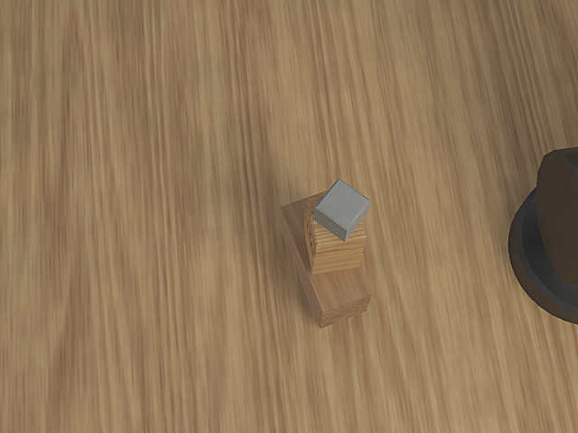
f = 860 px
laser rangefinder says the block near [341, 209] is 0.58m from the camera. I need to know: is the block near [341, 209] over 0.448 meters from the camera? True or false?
True.
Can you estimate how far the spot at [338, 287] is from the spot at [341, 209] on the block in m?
About 0.105 meters.
